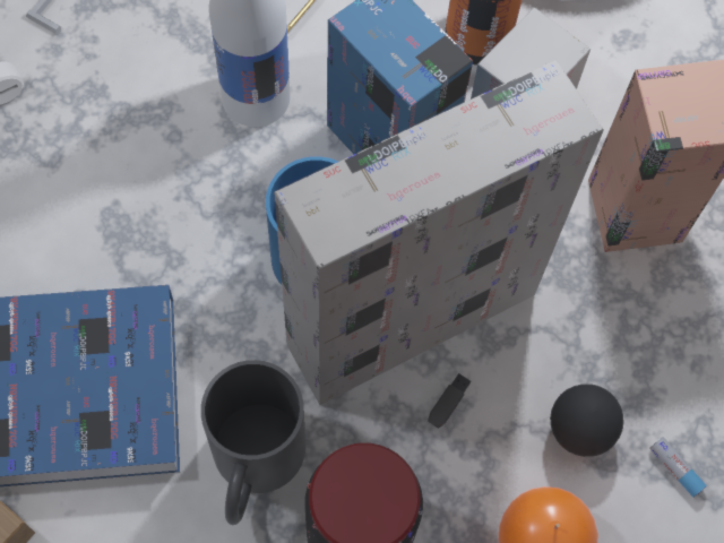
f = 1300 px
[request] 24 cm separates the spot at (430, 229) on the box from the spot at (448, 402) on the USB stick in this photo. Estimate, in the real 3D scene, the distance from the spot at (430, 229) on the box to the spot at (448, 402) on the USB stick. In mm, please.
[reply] 240
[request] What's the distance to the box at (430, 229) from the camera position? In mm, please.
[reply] 742
